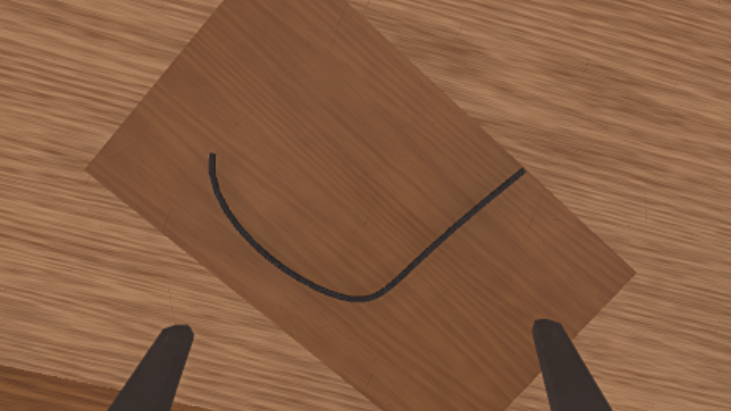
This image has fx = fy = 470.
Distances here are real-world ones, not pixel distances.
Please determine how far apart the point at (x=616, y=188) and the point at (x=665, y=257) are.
7 centimeters
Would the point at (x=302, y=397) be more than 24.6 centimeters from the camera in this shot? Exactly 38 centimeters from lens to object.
Yes
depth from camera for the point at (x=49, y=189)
35.8 centimeters
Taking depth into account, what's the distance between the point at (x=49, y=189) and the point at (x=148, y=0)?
15.4 centimeters
